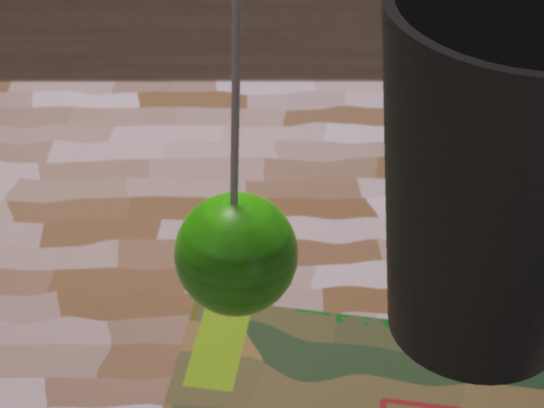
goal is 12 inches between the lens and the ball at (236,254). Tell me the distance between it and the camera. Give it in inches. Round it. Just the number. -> 13
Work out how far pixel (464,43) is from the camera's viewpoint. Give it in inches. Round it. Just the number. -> 12
